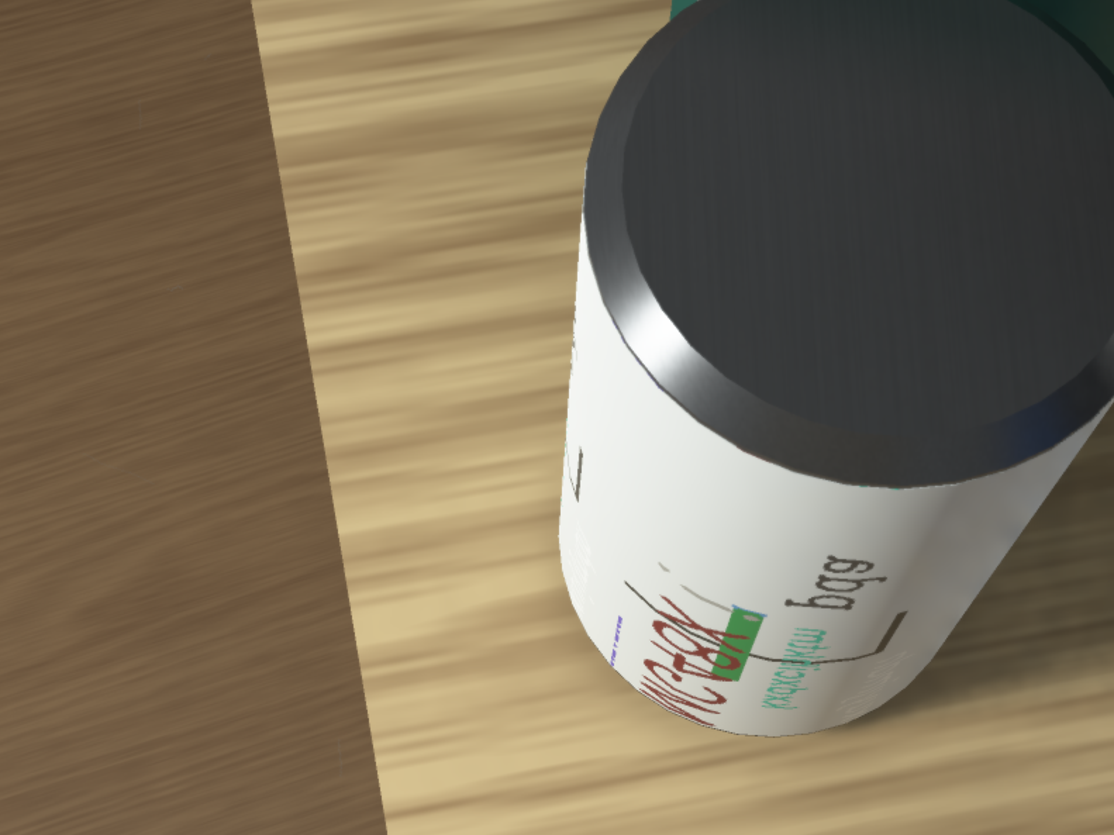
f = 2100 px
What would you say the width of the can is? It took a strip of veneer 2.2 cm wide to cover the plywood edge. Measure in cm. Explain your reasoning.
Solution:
Depth ≈ 23.7 cm
Edges: (585, 171), (1046, 495)
Size in pixels = √((1046 - 585)² + (495 - 171)²) = 563 px
True size = depth × size in pixels / focal length = 23.7 × 563 / 2100 = 6.4 cm
